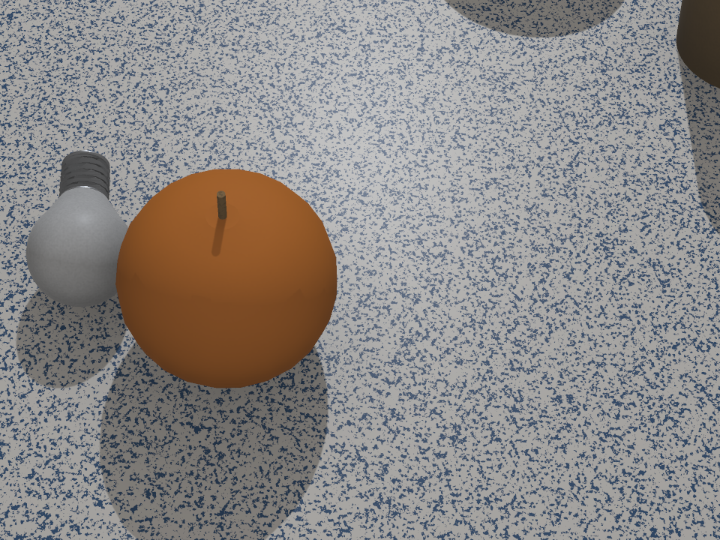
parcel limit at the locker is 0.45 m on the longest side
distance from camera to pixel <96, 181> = 0.43 m
